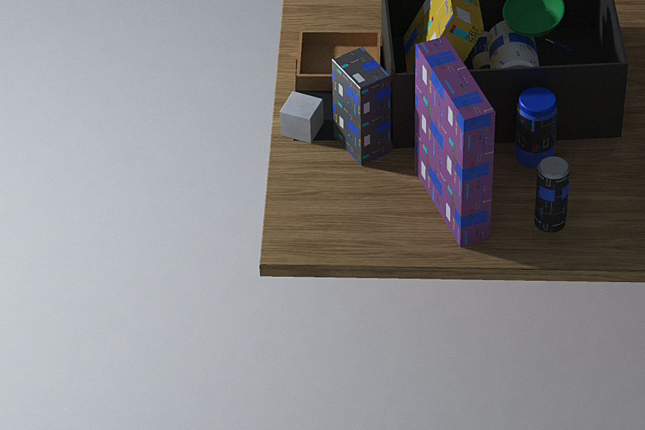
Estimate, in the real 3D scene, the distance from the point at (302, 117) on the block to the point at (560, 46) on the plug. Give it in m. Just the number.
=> 0.53
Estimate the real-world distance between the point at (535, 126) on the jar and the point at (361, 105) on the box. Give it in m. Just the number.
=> 0.3
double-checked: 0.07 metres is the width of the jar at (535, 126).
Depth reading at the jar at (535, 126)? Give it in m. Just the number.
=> 3.97
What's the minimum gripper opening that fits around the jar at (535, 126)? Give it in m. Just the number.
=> 0.07
